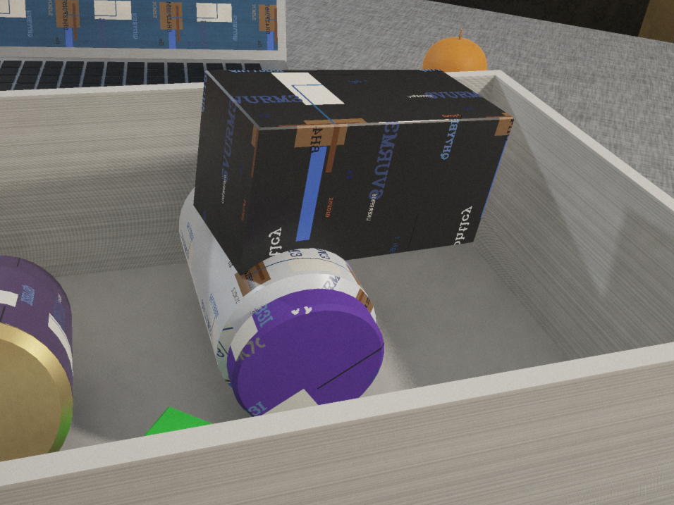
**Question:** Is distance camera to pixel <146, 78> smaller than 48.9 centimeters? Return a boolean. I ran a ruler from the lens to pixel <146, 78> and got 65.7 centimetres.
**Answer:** false

